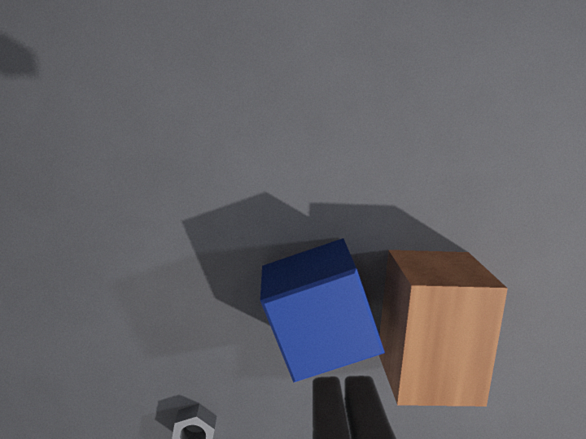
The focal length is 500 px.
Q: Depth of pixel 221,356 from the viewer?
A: Estimated at 0.201m.
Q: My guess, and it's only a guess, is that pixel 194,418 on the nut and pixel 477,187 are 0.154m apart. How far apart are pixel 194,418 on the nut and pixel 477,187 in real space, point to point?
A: I get 0.141m.
